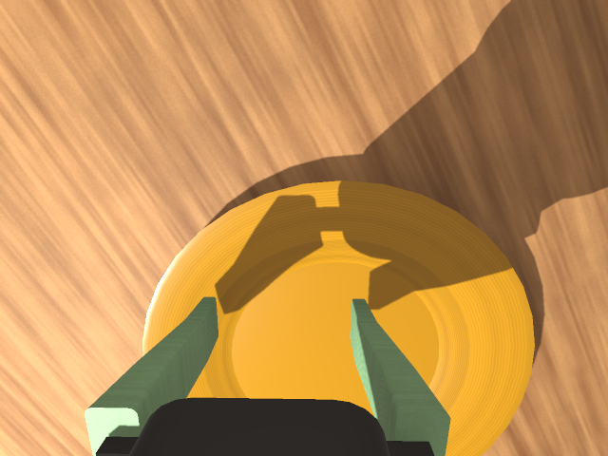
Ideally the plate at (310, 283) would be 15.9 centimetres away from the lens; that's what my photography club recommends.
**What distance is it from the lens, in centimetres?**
17

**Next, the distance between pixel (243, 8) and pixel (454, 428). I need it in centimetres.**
22.6

